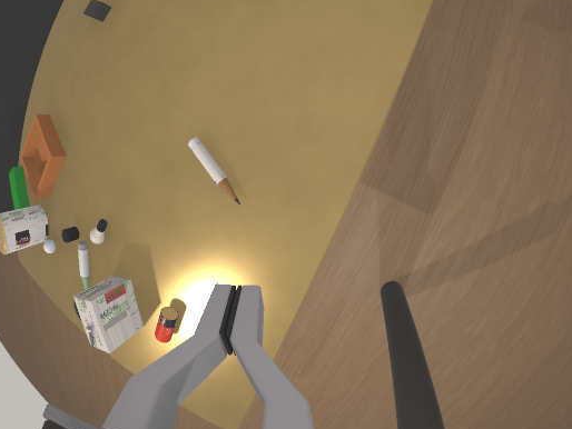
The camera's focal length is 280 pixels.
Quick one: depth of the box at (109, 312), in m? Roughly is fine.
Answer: 0.31 m
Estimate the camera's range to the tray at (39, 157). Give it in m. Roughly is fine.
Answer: 0.39 m
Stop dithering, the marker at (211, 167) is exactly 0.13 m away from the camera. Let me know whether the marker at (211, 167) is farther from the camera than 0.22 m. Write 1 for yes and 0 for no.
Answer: 0
